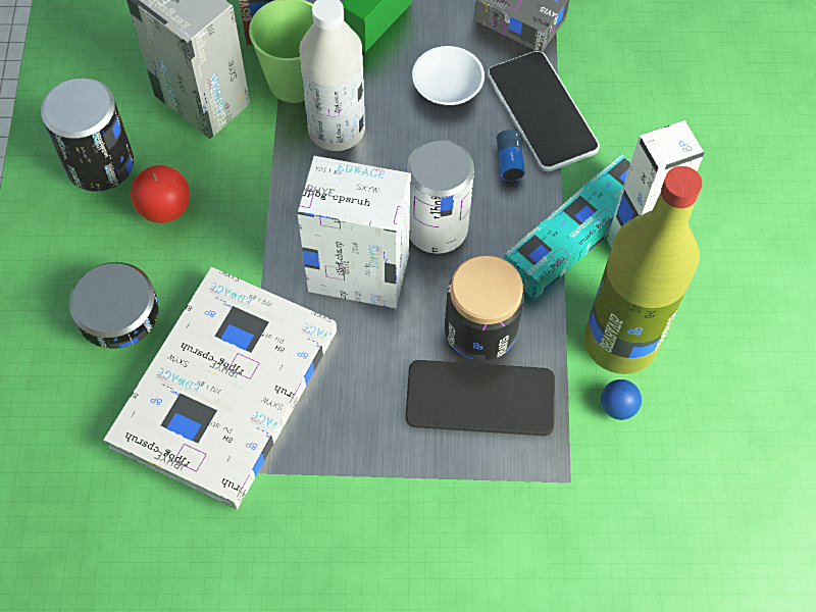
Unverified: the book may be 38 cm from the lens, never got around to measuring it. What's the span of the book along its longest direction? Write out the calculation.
Distance from the camera ≈ 120.4 cm
Endpoints: (169, 476), (271, 294)
Size in the image = √((271 − 169)² + (476 − 294)²) = 209 px
Focal length ≈ 1230 px
Real size = distance from the camera × size in the image ÷ focal length = 120.4 × 209 ÷ 1230 = 20.5 cm
